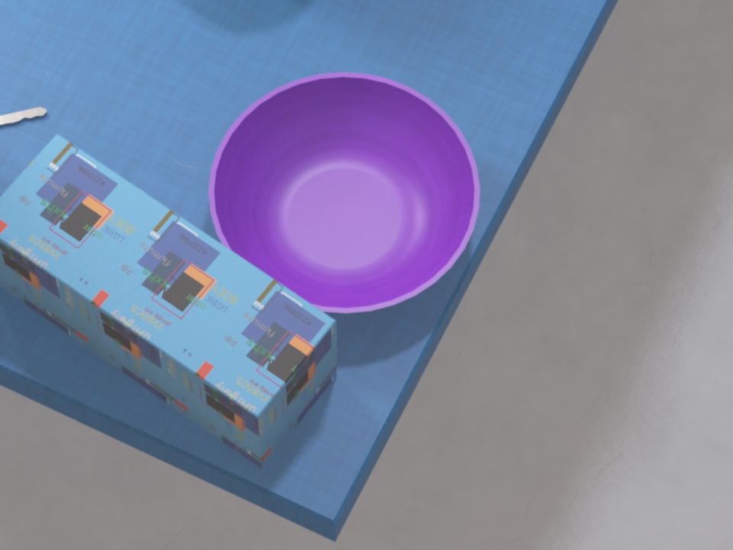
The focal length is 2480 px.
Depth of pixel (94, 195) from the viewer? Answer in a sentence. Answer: The camera is 1.35 metres from pixel (94, 195).
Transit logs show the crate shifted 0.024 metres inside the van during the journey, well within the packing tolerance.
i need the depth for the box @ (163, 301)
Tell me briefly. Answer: Somewhere near 1.32 metres.
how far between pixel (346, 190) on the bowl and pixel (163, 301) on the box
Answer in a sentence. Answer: It comes to 0.16 metres.
